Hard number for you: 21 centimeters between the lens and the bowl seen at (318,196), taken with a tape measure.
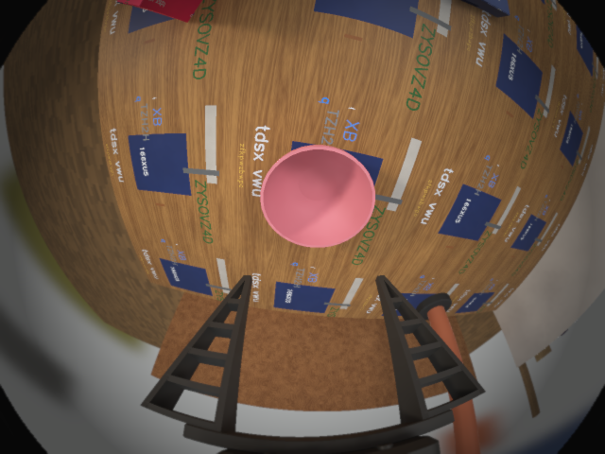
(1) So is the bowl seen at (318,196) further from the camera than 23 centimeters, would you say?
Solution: no
